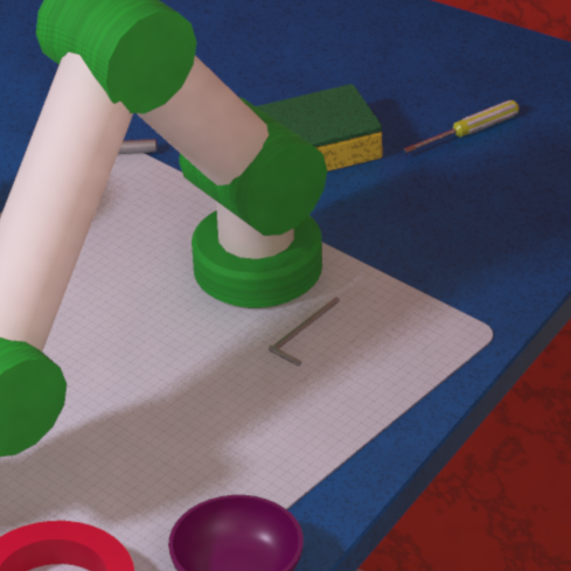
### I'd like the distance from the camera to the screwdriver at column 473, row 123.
About 2.03 m.

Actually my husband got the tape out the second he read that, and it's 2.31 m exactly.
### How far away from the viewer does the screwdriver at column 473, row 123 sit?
2.31 m.

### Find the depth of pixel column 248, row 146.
About 2.03 m.

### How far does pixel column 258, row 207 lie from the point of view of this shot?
About 2.05 m.

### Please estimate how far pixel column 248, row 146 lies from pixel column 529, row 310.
About 0.29 m.

